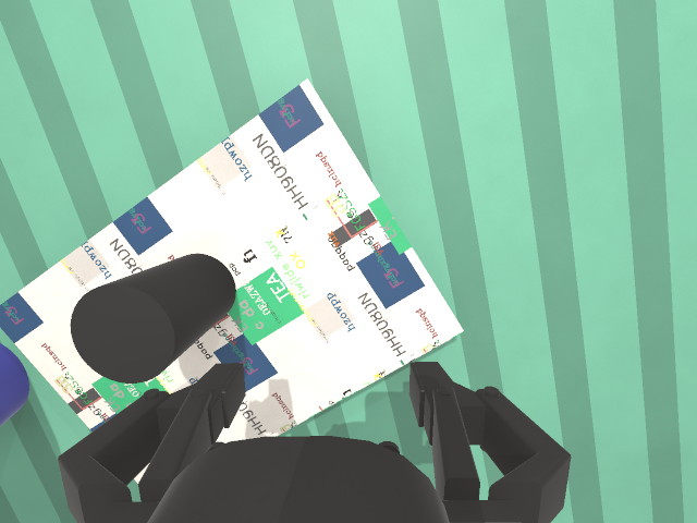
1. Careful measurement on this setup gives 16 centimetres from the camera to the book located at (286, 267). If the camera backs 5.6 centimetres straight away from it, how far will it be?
21.6 centimetres
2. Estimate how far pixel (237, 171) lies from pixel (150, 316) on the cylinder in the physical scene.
approx. 7.4 centimetres
